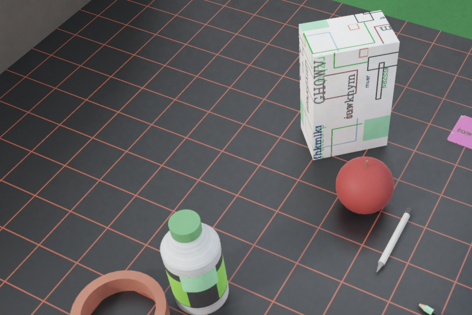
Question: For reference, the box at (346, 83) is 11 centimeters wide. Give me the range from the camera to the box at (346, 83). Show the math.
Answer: Physical size = 11.0 cm (from the question)
Opposite edges: (300, 86), (394, 84)
Size in the image = √((394 - 300)² + (86 - 84)²) = 94 px
Focal length ≈ 650 px
Distance = focal length · physical size / size in the image = 650 · 11.0 / 94 = 76.1 cm
